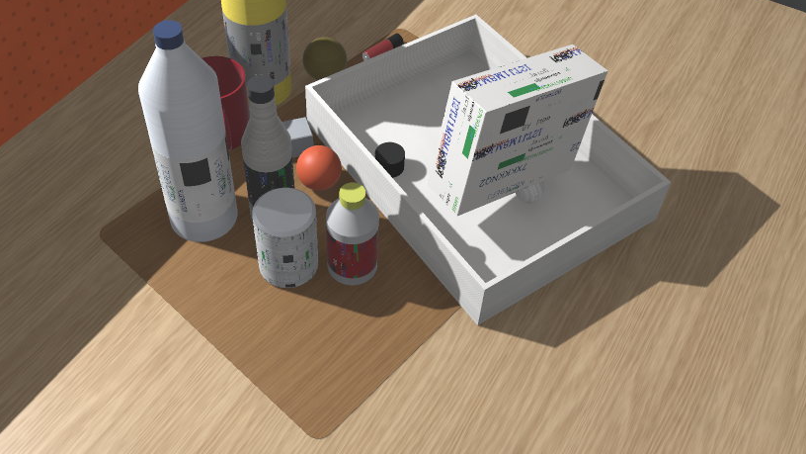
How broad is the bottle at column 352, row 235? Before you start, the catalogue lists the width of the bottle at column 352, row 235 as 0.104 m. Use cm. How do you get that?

Physical size = 10.4 cm (as stated)
No estimate is needed, so the answer is 10.4 cm.
